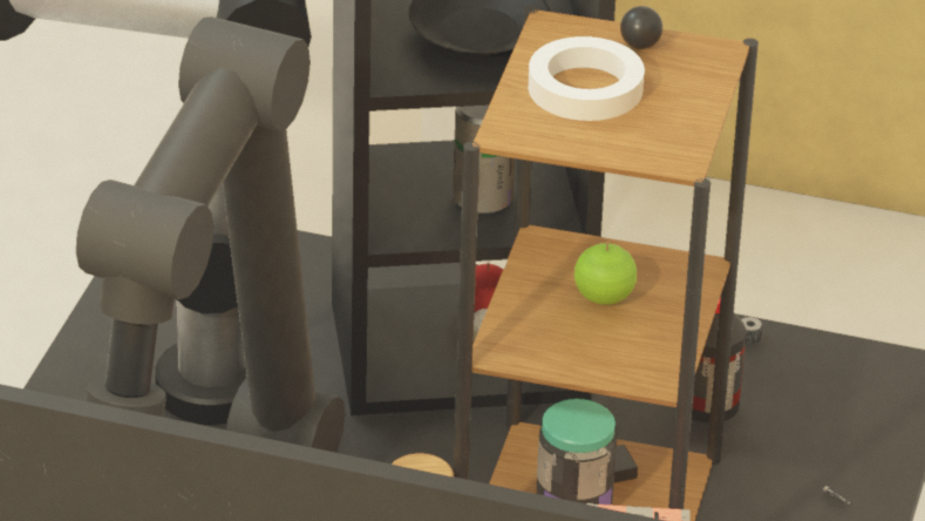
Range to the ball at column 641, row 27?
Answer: 11.6 ft
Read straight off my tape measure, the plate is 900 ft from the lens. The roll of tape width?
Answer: 0.4 ft
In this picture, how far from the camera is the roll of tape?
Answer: 11.3 ft
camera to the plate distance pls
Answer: I think there's been a mix-up: it looks like 12.5 ft, not 900 ft.
